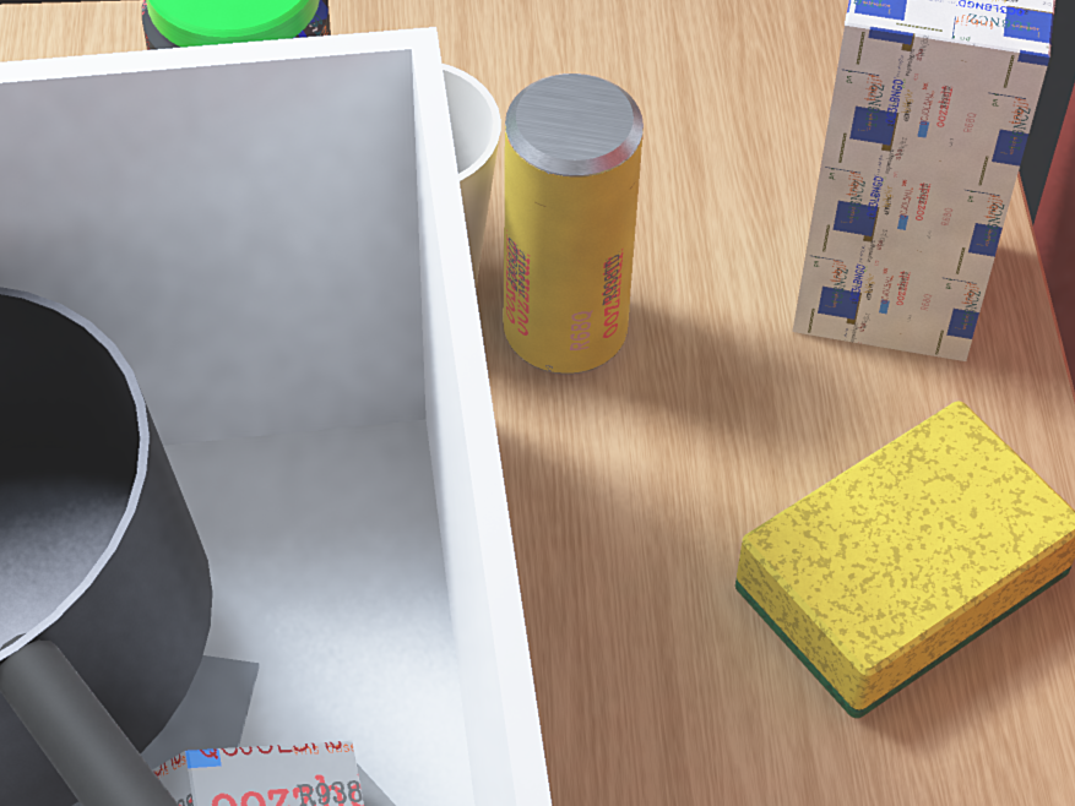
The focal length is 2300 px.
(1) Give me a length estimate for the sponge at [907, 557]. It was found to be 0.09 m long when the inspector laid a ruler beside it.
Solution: The span of the sponge at [907, 557] along its longest direction is 0.09 m.
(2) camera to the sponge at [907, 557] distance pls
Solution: Relative to the camera, the sponge at [907, 557] sits at a depth of 0.659 m.
